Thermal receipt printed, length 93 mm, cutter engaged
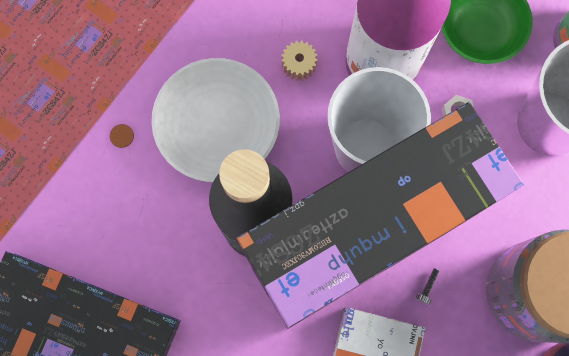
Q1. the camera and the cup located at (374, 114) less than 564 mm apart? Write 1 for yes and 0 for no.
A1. 0

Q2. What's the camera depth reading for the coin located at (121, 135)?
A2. 721 mm

